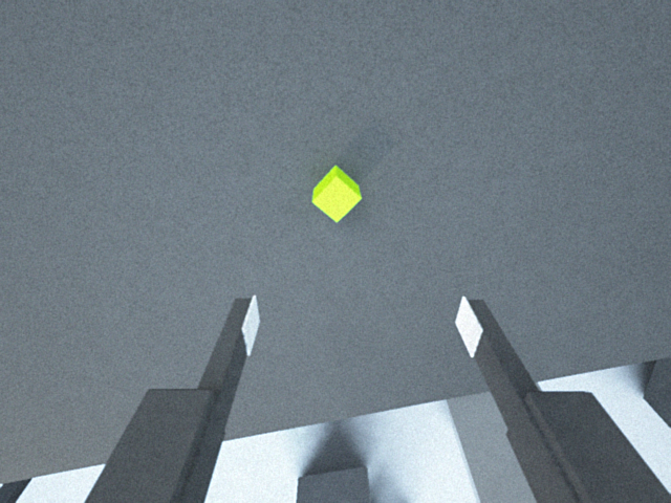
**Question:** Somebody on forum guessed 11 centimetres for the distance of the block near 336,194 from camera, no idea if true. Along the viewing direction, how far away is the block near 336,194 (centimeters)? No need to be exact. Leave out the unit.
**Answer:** 17

